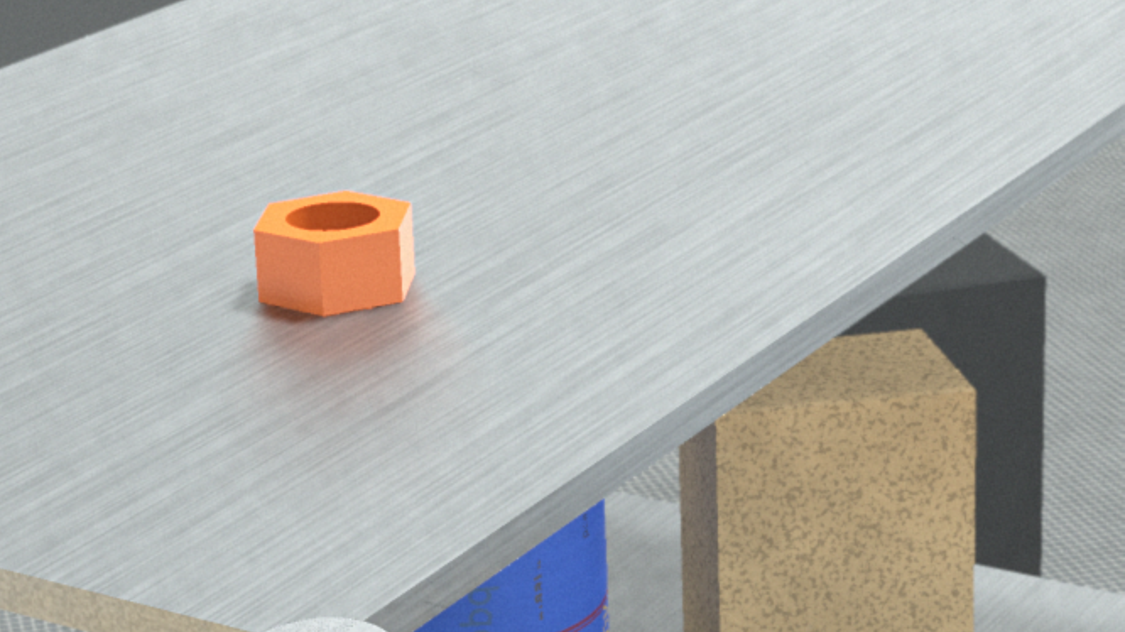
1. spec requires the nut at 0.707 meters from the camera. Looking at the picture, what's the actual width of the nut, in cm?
2.7 cm.
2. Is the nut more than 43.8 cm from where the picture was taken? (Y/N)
Y.
